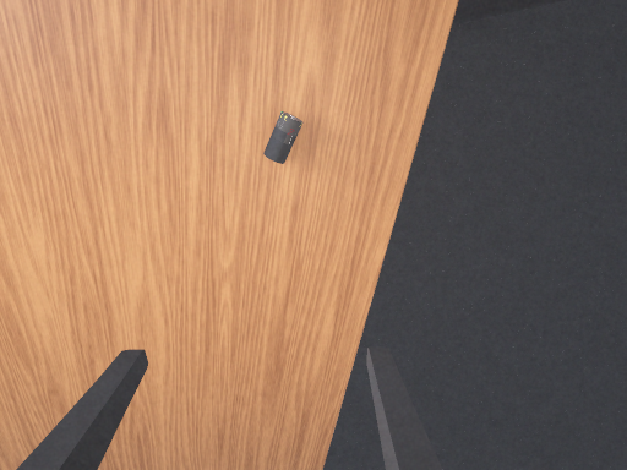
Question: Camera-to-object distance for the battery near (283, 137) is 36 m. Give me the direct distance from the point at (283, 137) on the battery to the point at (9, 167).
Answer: 32.2 cm

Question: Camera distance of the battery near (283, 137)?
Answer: Roughly 36.1 cm. The 36 m figure must have the wrong number or unit.

